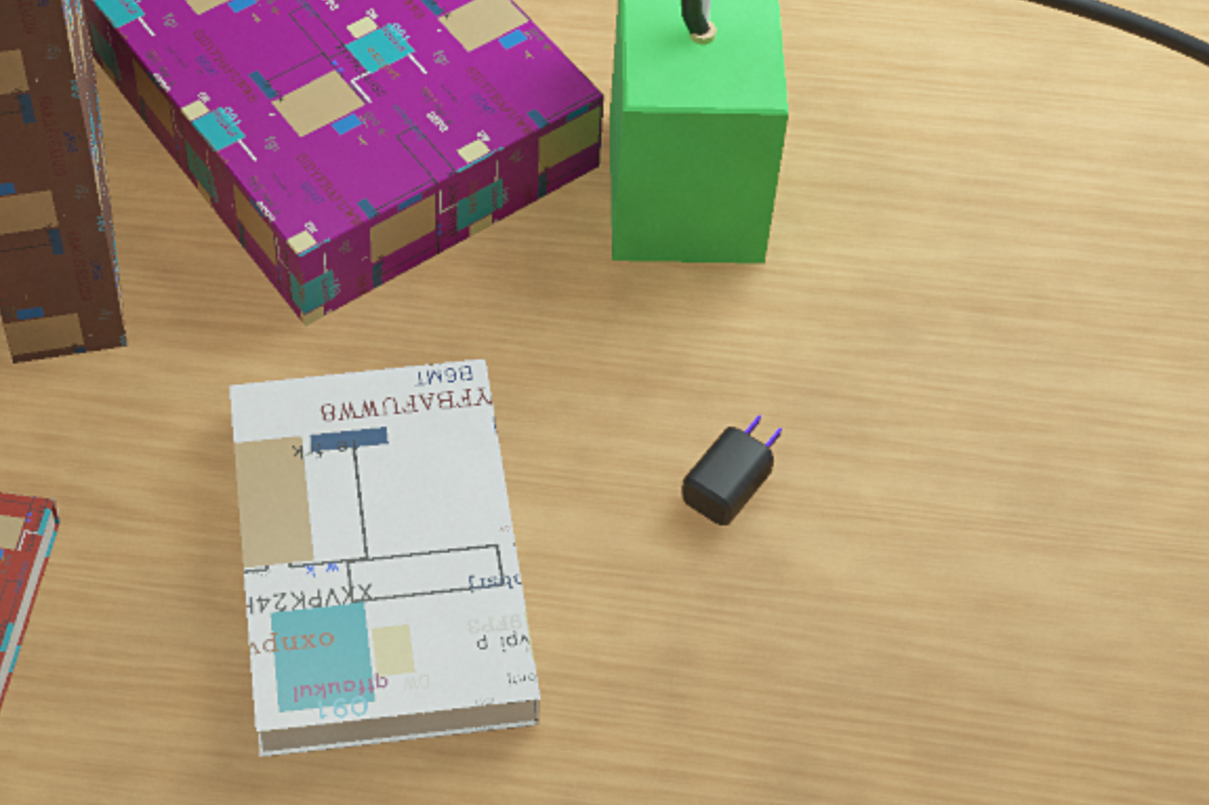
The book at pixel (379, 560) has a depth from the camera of 1.15 m.
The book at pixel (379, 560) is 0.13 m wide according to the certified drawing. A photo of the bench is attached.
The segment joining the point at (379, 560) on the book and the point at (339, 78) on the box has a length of 0.28 m.
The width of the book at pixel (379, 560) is 0.13 m.
